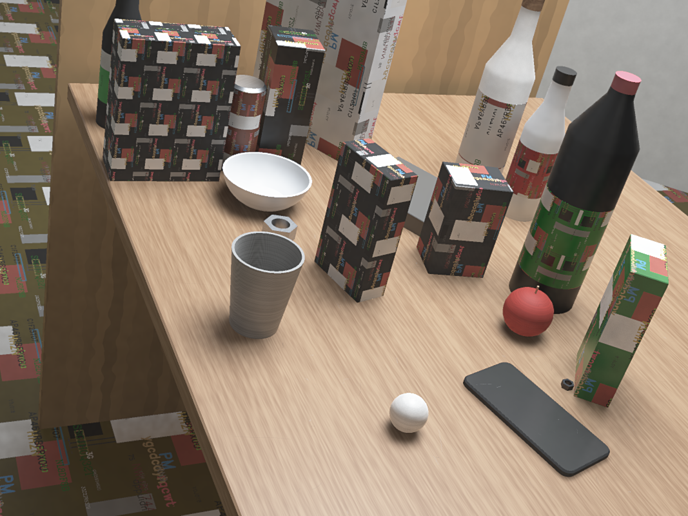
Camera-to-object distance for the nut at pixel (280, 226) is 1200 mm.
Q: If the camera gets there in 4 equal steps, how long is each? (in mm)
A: 300 mm.
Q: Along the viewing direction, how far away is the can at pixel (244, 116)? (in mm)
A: 1253 mm.
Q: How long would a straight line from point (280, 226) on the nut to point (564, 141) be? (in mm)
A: 370 mm.
